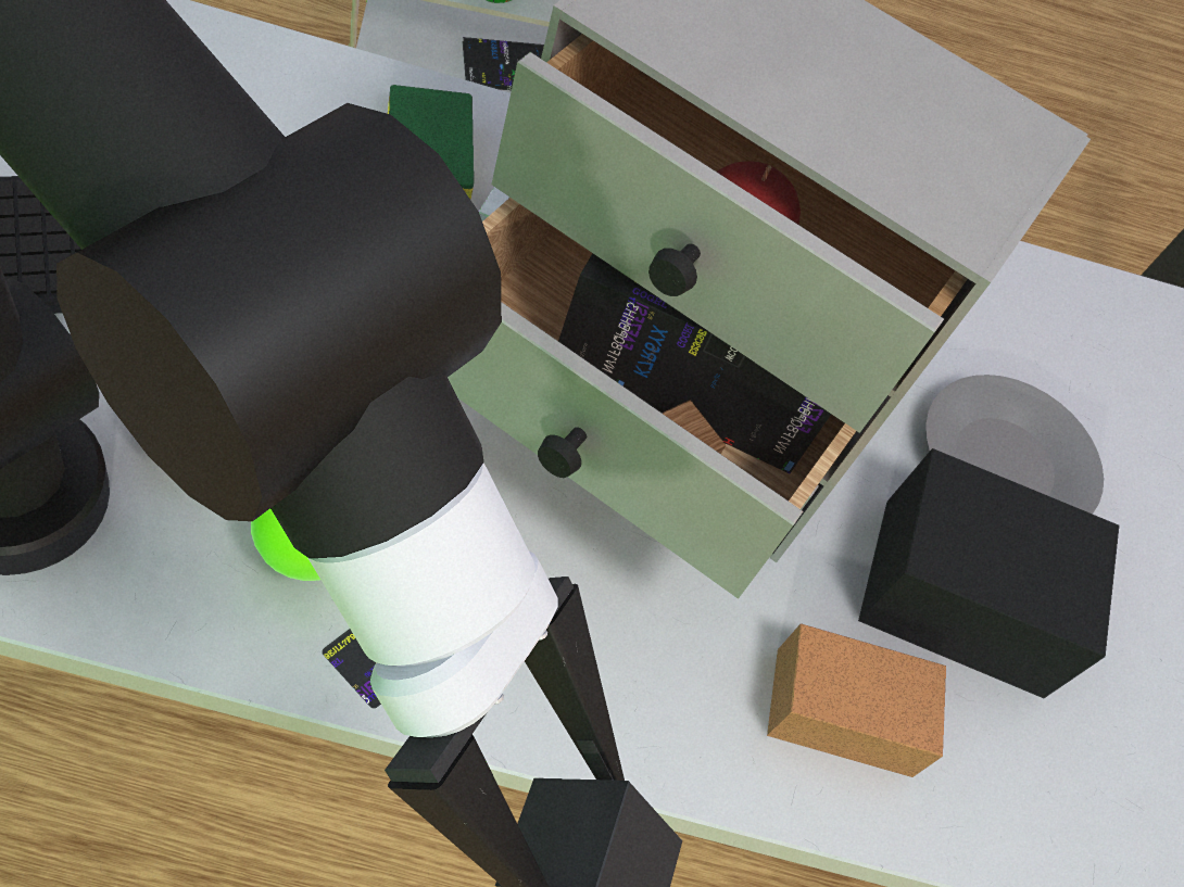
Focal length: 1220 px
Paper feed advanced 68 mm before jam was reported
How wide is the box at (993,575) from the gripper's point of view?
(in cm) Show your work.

Depth ≈ 87.8 cm
Edge pixels: (880, 529), (1108, 622)
Span in pixels = √((1108 - 880)² + (622 - 529)²) = 246 px
True span = depth · span in pixels / focal length = 87.8 · 246 / 1220 = 17.7 cm
